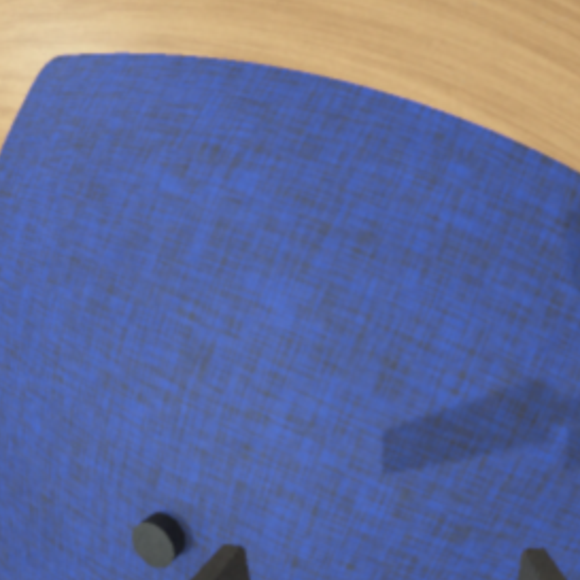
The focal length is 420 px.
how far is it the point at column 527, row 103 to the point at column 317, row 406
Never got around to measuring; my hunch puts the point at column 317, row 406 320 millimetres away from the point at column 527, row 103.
Going straight from the point at column 527, row 103 to the point at column 317, row 406 covers 172 millimetres.

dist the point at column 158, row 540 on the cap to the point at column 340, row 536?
A string stretched from the point at column 158, row 540 on the cap to the point at column 340, row 536 would measure 93 millimetres.

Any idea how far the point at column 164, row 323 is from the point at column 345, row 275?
Between the point at column 164, row 323 and the point at column 345, row 275, the distance is 89 millimetres.

